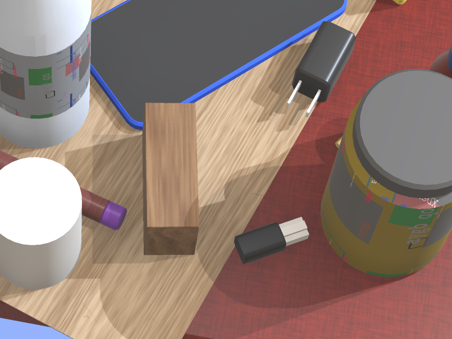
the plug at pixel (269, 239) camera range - 98.3 cm
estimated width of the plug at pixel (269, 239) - 1.7 cm
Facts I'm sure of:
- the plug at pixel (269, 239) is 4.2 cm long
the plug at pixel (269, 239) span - 4.2 cm
